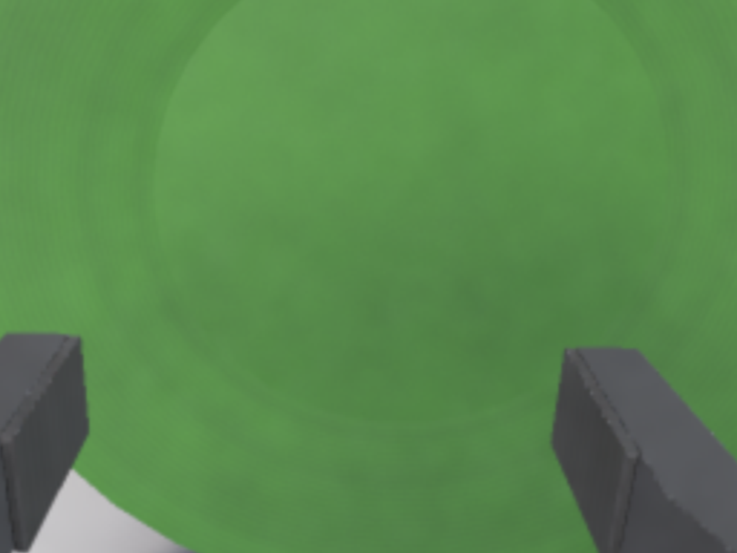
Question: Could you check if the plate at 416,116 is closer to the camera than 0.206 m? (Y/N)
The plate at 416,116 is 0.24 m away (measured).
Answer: N

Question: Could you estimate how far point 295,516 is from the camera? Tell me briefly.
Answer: It's 0.291 m away.

